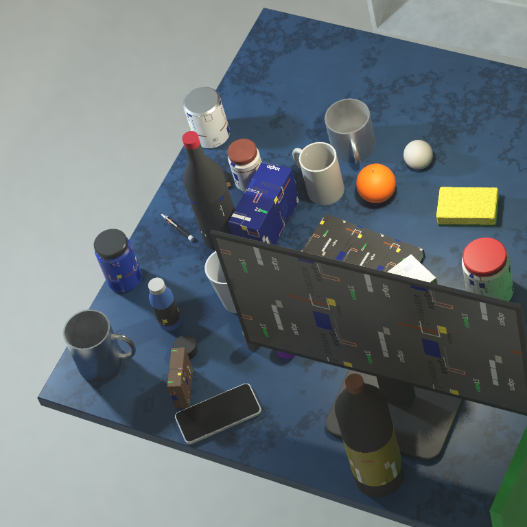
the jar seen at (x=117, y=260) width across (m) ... 0.07
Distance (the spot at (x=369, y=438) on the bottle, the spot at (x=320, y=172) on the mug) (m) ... 0.66
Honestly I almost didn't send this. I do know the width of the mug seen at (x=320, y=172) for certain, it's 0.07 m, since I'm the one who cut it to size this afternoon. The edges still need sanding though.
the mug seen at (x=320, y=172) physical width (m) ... 0.07
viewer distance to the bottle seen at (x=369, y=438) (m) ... 3.42
